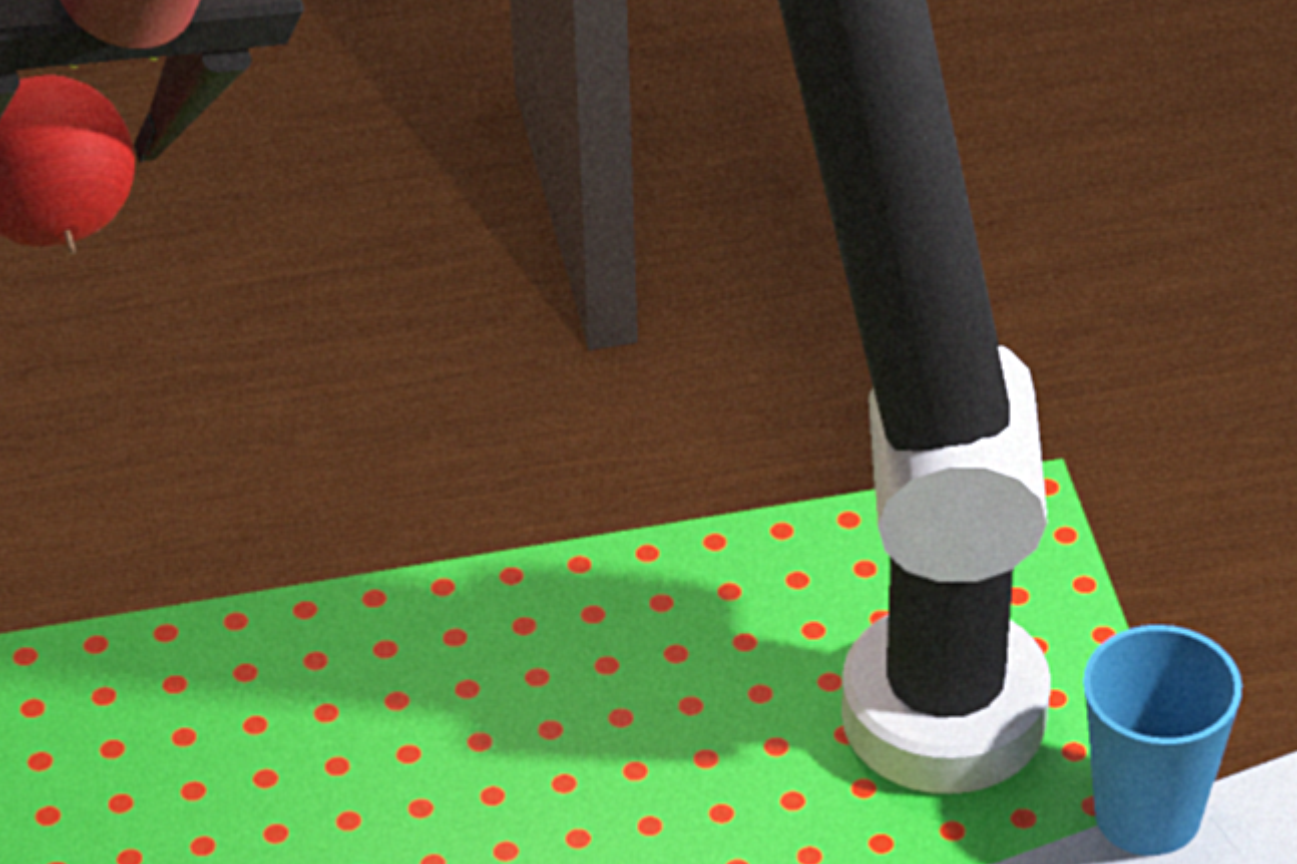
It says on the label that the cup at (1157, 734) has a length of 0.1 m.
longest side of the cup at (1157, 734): 0.1 m
